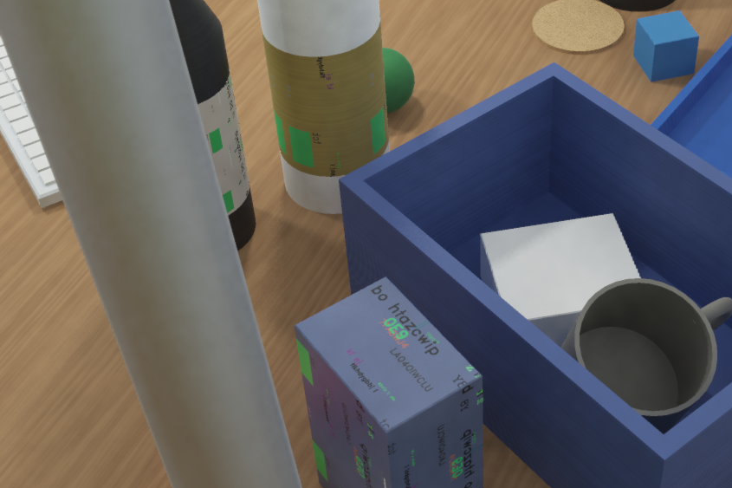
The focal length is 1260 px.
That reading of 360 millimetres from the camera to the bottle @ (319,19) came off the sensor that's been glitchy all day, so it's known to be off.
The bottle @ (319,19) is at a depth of 878 millimetres.
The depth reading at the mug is 838 millimetres.
